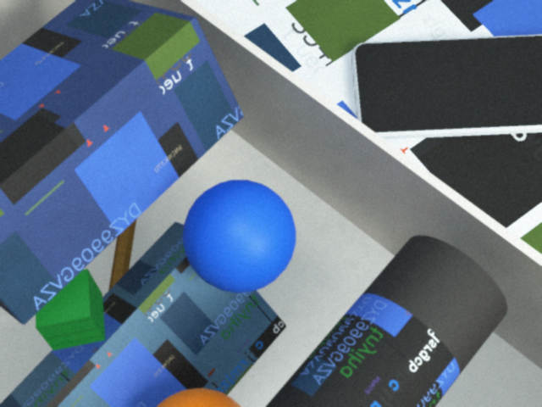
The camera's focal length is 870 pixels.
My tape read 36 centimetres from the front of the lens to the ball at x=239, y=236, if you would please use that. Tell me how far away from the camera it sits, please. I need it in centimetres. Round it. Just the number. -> 36
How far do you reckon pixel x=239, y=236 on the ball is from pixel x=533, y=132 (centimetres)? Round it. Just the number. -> 23
